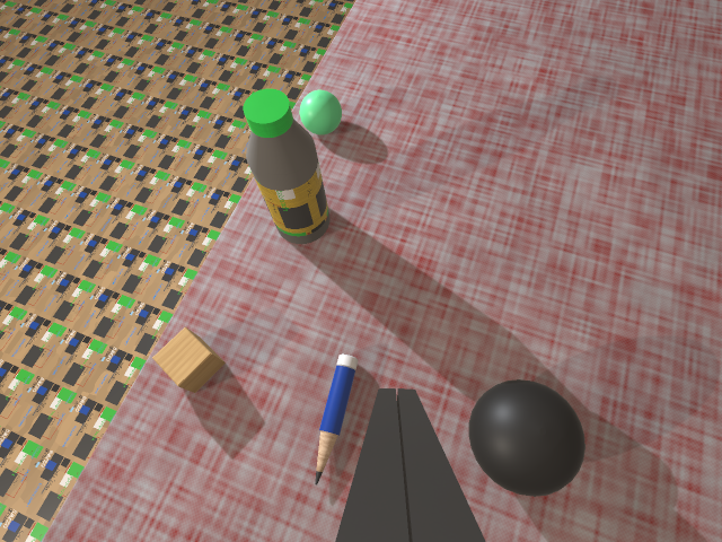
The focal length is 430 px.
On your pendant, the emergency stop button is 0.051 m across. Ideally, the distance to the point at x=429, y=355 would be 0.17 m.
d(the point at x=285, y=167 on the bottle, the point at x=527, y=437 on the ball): 0.233 m
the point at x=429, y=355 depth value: 0.347 m
